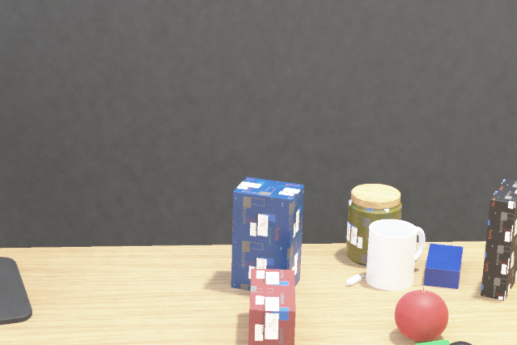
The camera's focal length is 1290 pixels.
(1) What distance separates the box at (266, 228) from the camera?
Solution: 1.93 m
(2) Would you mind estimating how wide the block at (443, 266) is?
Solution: 0.05 m
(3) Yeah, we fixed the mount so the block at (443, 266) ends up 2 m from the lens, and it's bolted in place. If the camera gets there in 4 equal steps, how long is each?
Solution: 0.5 m
